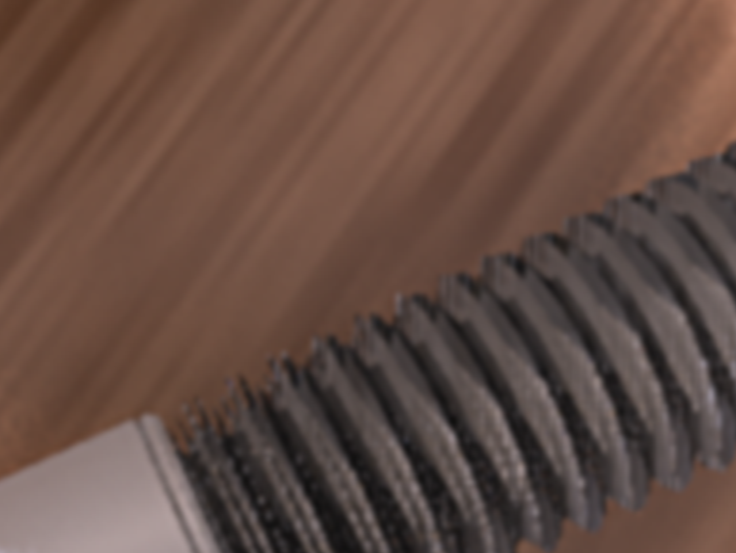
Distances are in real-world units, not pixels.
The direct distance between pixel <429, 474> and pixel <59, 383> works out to 1.3 inches.
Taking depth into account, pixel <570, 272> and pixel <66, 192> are 1.6 inches apart.
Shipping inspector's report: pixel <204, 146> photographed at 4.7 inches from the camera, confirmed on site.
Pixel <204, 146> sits 4.7 inches from the camera.
